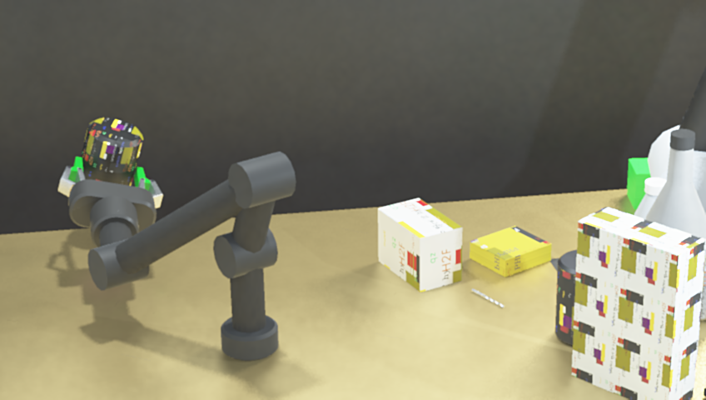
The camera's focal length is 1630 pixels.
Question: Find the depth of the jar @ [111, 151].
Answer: 2.32 metres

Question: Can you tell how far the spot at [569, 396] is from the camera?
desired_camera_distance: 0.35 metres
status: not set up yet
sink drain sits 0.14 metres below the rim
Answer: 2 metres

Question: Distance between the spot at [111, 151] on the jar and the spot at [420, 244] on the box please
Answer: 0.46 metres

